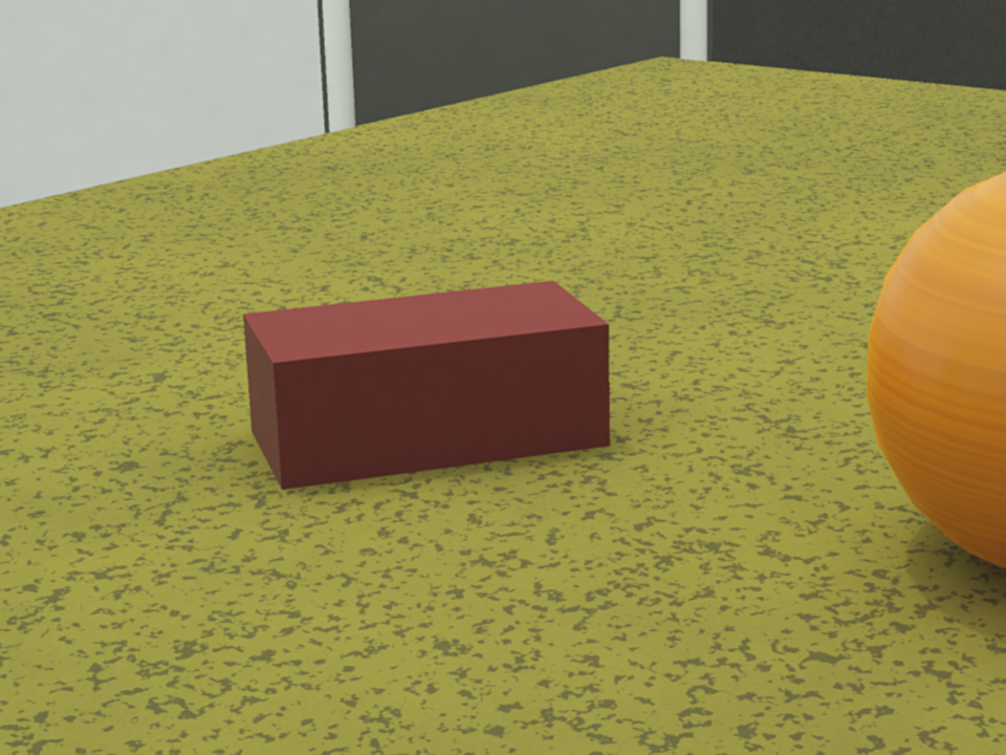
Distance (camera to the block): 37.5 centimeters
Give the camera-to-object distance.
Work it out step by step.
Distance ≈ 37.5 cm (as stated)
So the depth is 37.5 cm.
